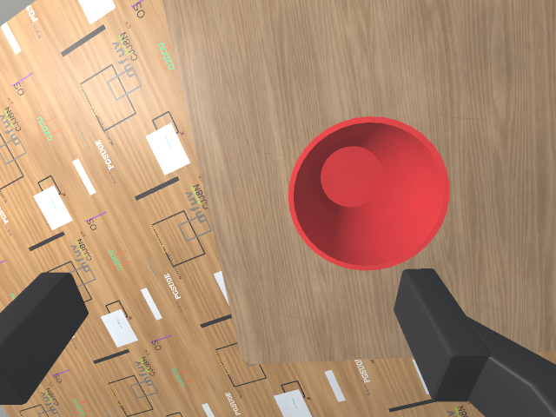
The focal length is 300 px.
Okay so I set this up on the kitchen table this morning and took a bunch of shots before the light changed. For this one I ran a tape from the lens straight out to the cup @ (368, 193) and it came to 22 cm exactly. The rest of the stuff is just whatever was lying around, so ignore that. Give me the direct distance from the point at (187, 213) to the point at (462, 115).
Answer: Approx. 21.4 cm.
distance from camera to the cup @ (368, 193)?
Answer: 22 cm.
